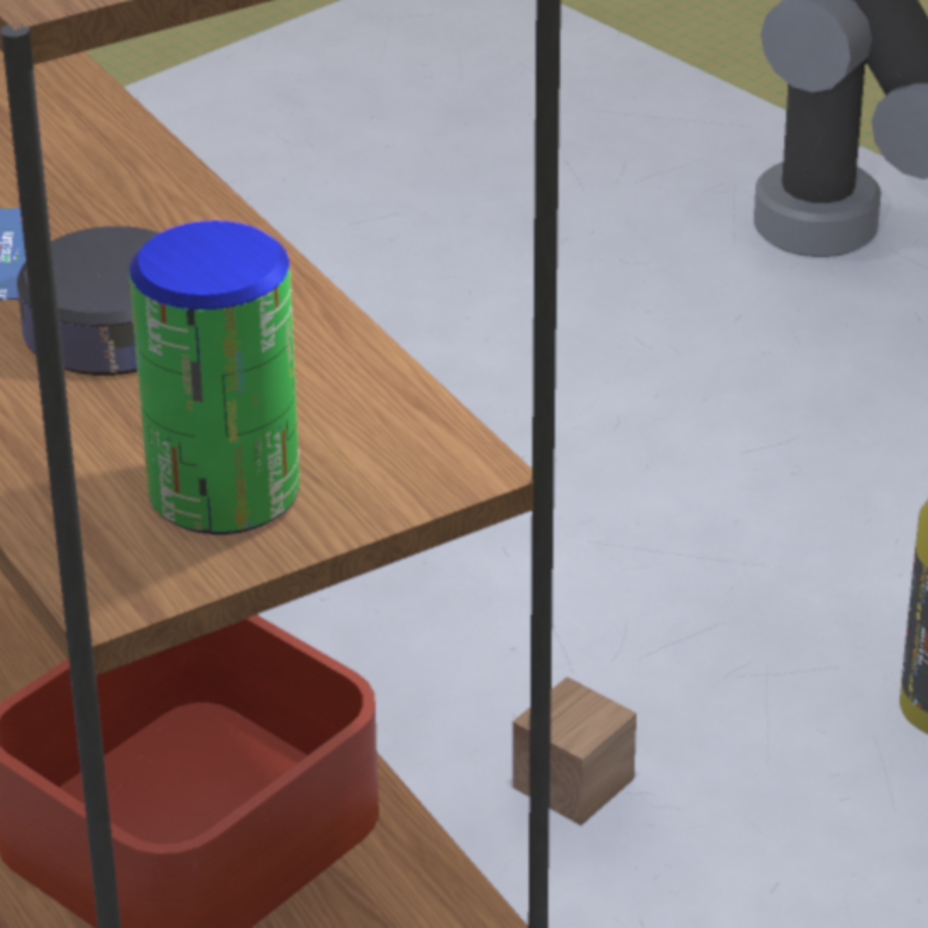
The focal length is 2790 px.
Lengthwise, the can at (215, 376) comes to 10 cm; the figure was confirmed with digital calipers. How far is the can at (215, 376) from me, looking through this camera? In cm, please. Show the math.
Physical span ~ 10.0 cm (given)
Endpoints: (205, 220), (229, 534)
Span in pixels = sqrt((229 - 205)**2 + (534 - 220)**2) = 315 px
Depth = focal length * physical span / span in pixels = 2790 * 10.0 / 315 = 88.6 cm
